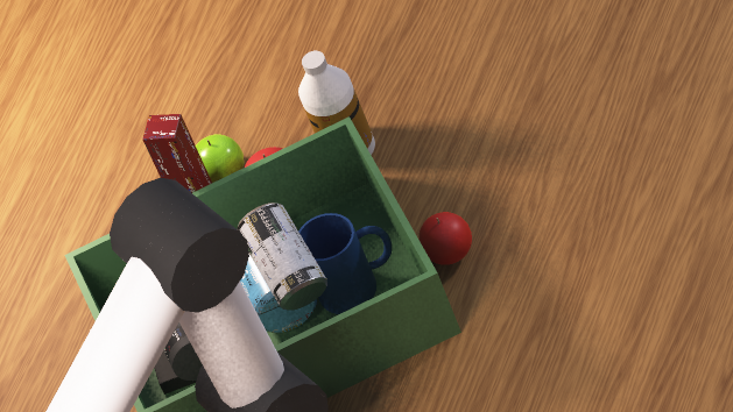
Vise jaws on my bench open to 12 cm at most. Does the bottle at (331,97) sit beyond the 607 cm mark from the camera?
No.
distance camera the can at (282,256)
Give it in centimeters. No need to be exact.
471
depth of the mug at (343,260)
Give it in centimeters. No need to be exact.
476
